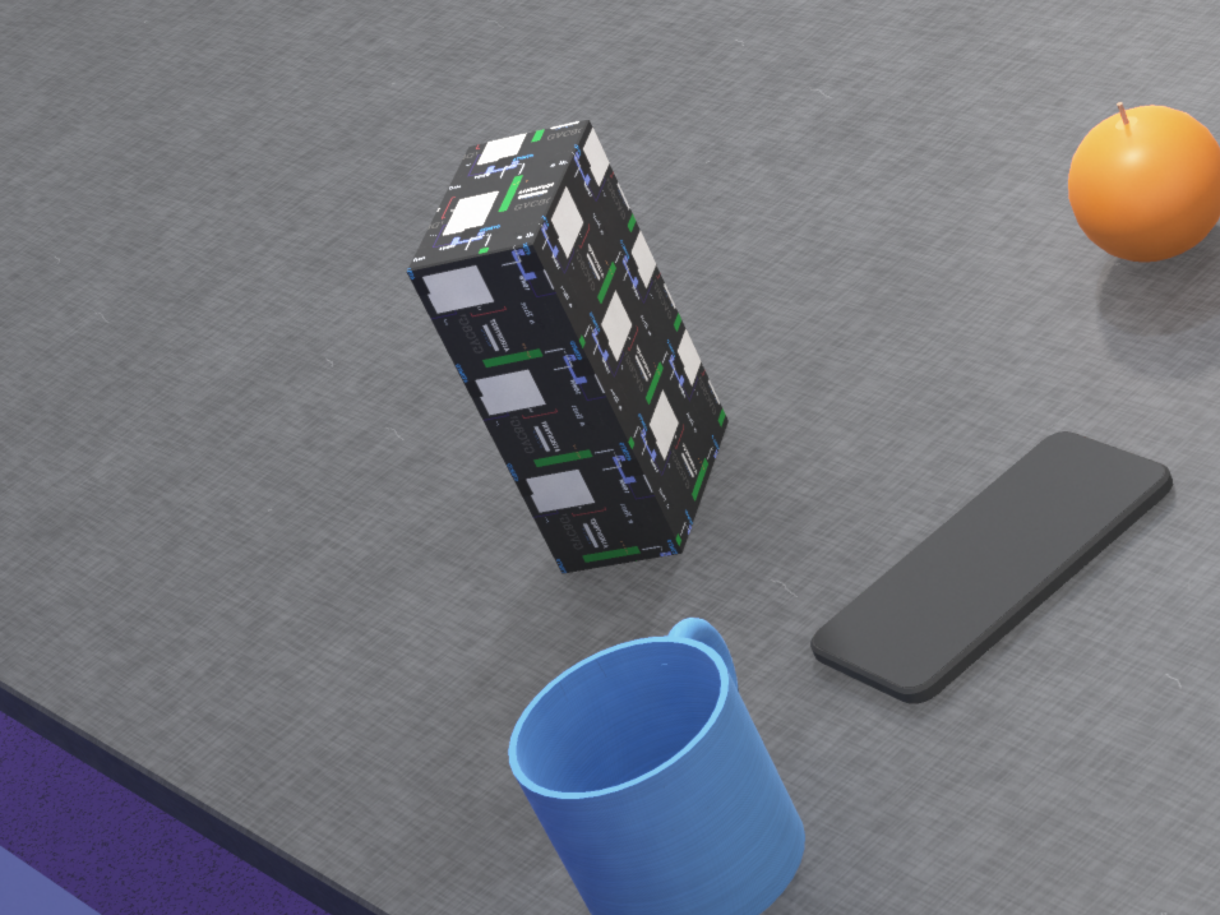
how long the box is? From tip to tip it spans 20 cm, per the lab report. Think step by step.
Actual span ~ 20.0 cm (from the question)
No estimate is needed, so the answer is 20.0 cm.
